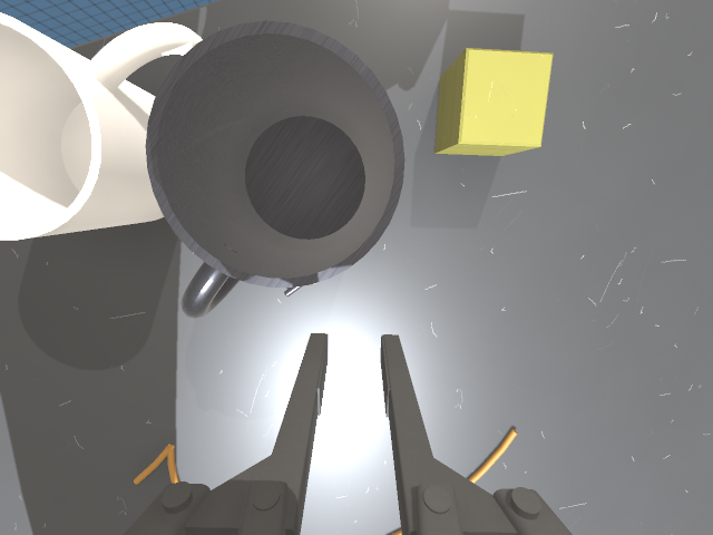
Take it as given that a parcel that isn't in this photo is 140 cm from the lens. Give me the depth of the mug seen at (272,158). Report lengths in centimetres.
18.8 cm.
